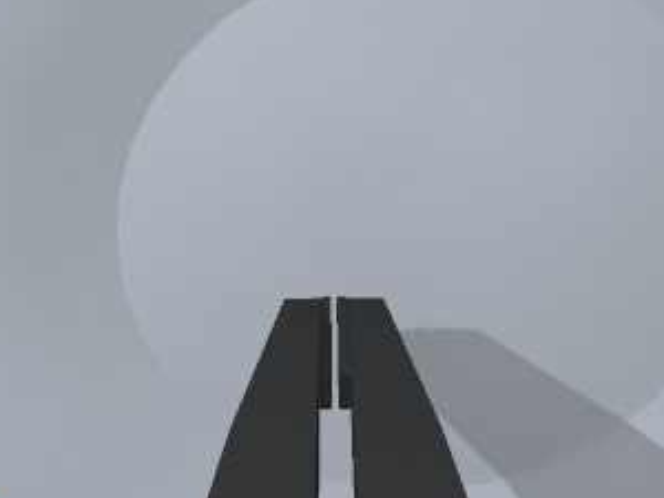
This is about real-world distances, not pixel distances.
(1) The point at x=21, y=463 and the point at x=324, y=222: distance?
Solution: The straight-line distance between the point at x=21, y=463 and the point at x=324, y=222 is 91 mm.
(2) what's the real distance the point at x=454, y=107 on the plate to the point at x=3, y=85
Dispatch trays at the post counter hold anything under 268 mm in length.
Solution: The 3D distance between the point at x=454, y=107 on the plate and the point at x=3, y=85 comes to 86 mm.
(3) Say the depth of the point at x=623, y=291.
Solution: The z-distance from the camera to the point at x=623, y=291 is 176 mm.
